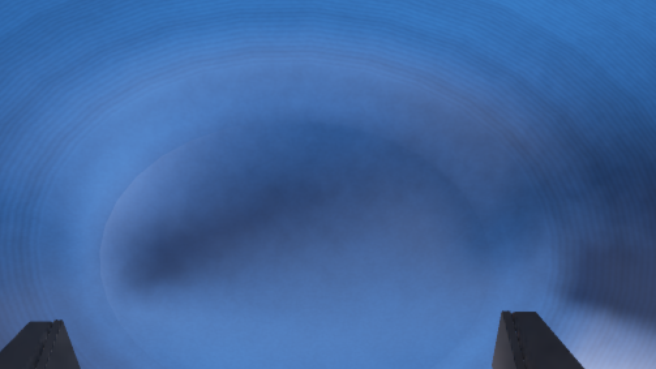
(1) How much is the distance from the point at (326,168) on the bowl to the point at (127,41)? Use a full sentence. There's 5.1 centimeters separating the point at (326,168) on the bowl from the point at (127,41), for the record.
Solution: The 3D distance between the point at (326,168) on the bowl and the point at (127,41) comes to 5.1 centimeters.
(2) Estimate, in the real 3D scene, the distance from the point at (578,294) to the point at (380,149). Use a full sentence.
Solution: Between the point at (578,294) and the point at (380,149), the distance is 6.3 centimeters.
